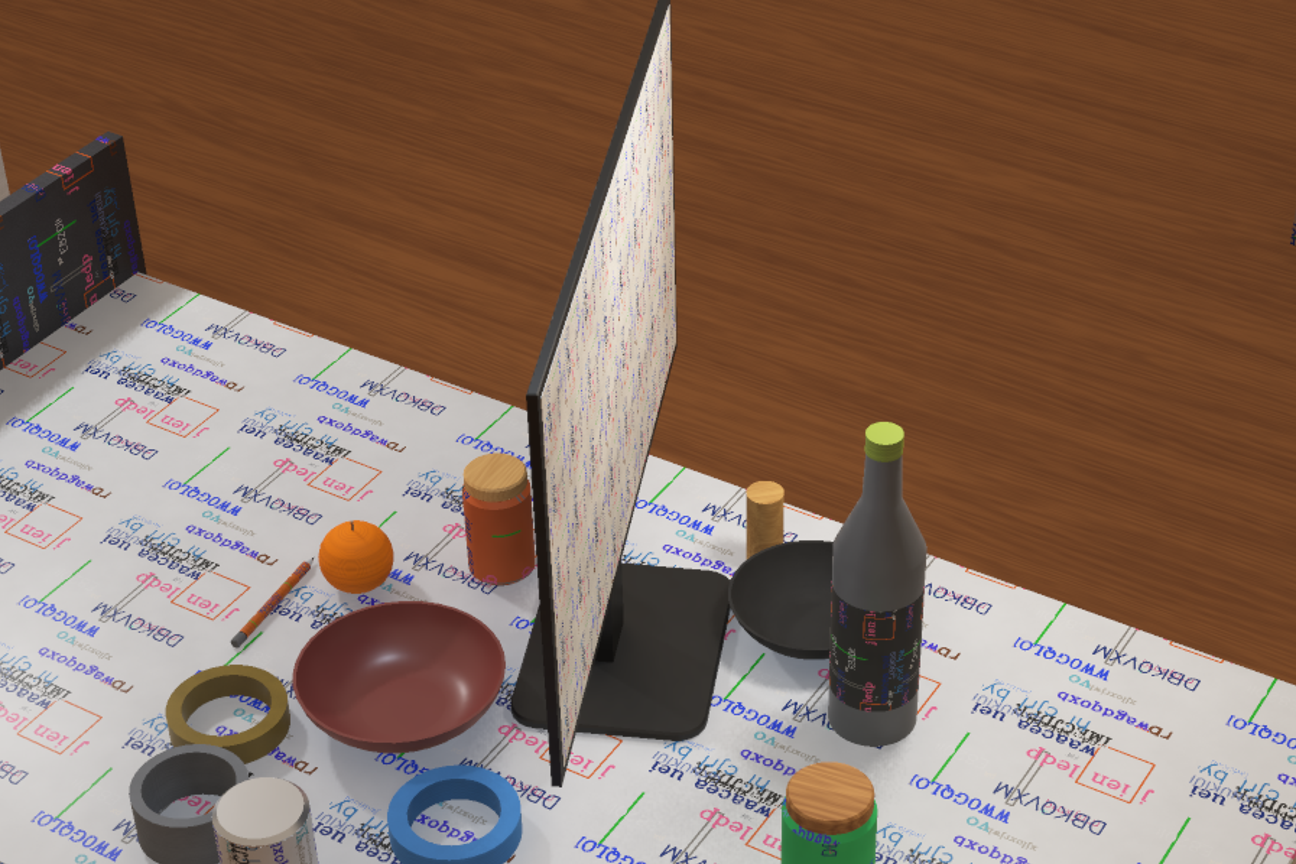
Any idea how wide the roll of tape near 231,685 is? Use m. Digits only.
0.11
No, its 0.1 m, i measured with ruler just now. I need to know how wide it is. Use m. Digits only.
0.1
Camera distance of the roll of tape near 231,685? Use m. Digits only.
2.05
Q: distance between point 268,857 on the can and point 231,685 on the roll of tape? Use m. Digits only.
0.28
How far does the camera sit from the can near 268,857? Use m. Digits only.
1.79
